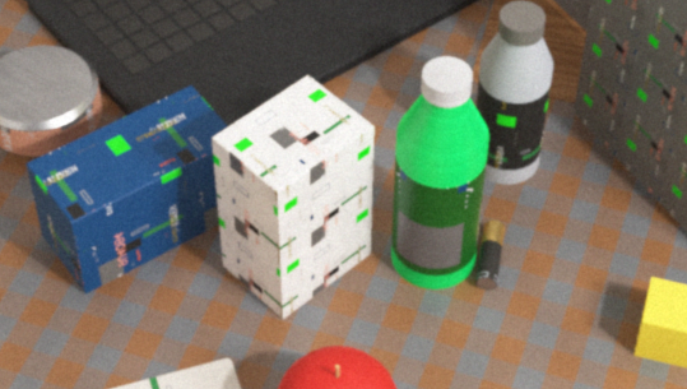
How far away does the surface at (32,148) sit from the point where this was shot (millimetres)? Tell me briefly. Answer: Around 1099 mm.
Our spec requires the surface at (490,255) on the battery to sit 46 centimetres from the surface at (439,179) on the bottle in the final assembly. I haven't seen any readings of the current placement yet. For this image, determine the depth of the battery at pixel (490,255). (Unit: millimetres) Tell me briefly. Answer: Around 1036 mm.
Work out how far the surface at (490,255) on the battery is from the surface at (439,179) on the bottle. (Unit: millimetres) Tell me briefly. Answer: Around 107 mm, point to point.
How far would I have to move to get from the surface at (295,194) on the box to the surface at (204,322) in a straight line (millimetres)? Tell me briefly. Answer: I'd say 131 mm.
